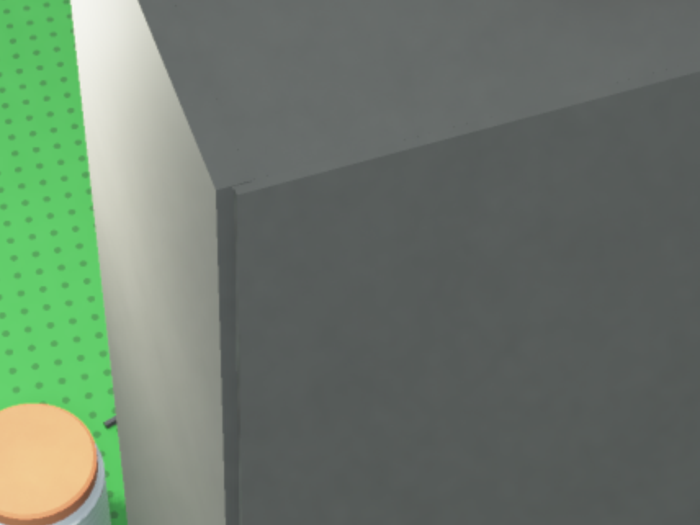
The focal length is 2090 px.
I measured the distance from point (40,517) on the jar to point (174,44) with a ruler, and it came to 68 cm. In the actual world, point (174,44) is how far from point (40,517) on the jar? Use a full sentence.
Point (40,517) on the jar and point (174,44) are 68 cm apart.
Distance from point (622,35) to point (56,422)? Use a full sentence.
Going straight from point (56,422) to point (622,35) covers 74.3 cm.
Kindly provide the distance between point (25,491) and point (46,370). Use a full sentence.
The vector from point (25,491) to point (46,370) has a length of 28 cm.
